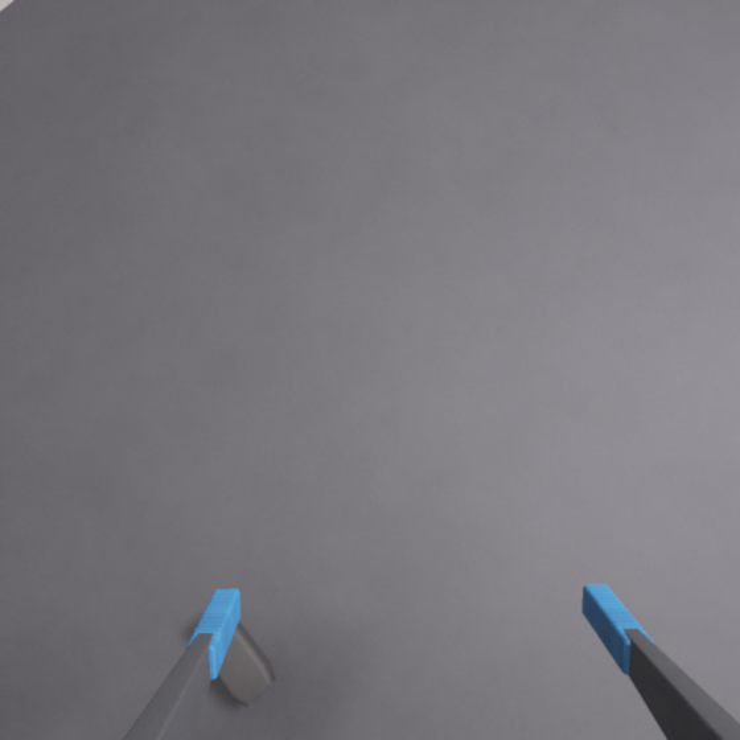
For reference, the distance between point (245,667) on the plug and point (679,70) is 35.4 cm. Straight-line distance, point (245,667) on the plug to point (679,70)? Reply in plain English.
Point (245,667) on the plug and point (679,70) are 35.4 cm apart.
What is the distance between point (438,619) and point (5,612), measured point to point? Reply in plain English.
The vector from point (438,619) to point (5,612) has a length of 17.3 cm.
